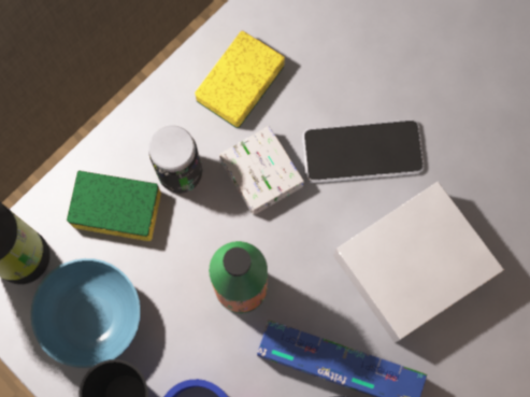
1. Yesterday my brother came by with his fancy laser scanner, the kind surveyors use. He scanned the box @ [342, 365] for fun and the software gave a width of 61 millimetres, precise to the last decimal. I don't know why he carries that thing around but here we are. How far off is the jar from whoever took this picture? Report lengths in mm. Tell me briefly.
It's 1336 millimetres away.
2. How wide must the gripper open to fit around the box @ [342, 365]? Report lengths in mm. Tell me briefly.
From what you told me, 61 millimetres.
